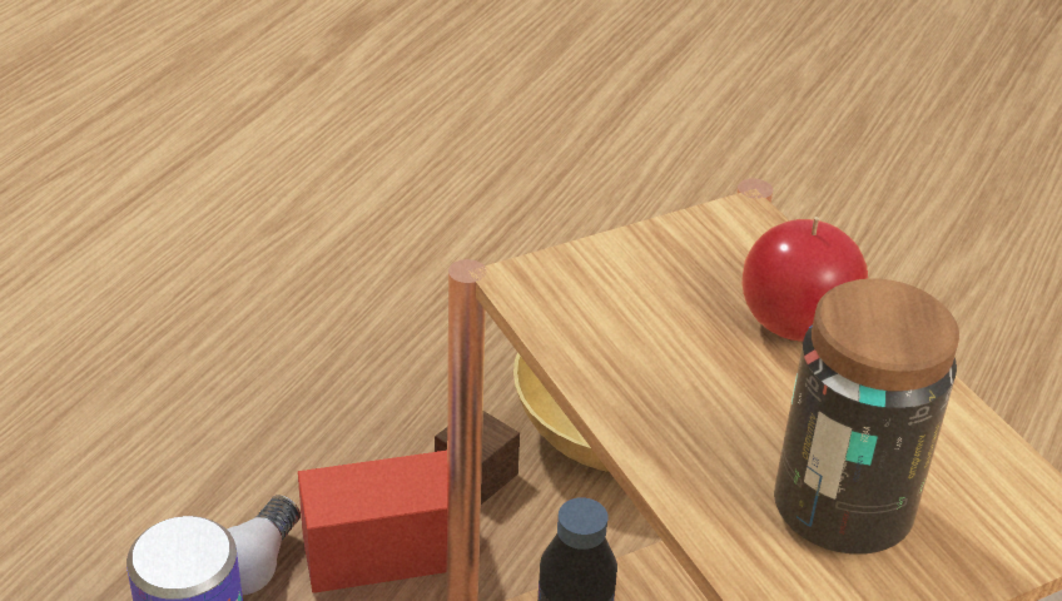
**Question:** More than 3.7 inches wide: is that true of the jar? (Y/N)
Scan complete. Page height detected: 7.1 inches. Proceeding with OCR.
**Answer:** N

